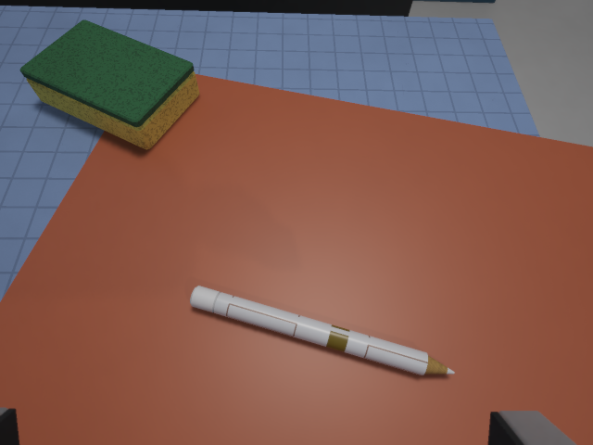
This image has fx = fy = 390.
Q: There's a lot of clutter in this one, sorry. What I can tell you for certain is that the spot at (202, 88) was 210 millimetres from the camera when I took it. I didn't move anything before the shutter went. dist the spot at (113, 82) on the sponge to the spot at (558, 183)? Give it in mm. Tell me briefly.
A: 213 millimetres
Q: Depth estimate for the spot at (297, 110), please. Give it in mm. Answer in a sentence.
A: It's 205 millimetres away.
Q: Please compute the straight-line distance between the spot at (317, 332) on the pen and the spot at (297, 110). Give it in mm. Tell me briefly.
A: 116 millimetres
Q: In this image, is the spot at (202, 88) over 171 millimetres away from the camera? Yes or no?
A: yes
